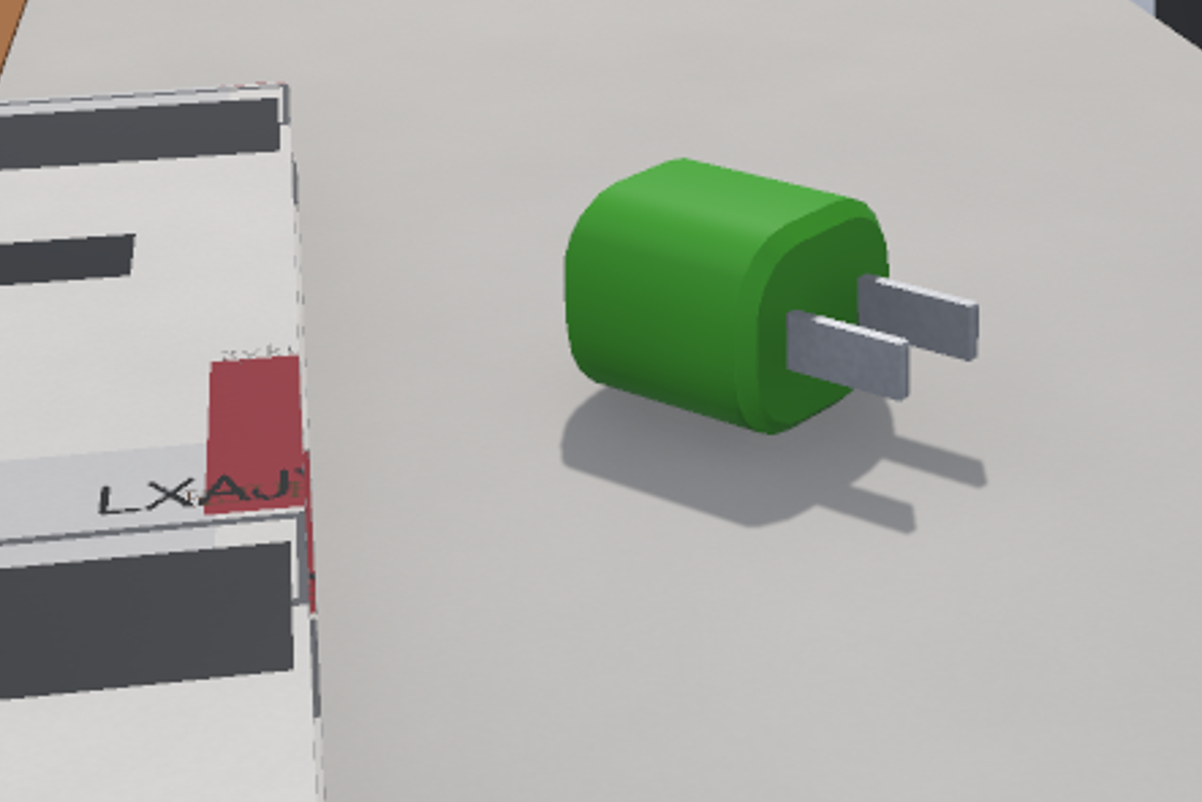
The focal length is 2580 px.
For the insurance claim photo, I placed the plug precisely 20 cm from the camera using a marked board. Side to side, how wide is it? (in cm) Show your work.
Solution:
Distance ≈ 20.0 cm, as given
Edges: (741, 424), (800, 187)
Apparent span = √((800 − 741)² + (424 − 187)²) = 244 px
Real span = distance × apparent span ÷ focal length = 20.0 × 244 ÷ 2580 = 1.9 cm
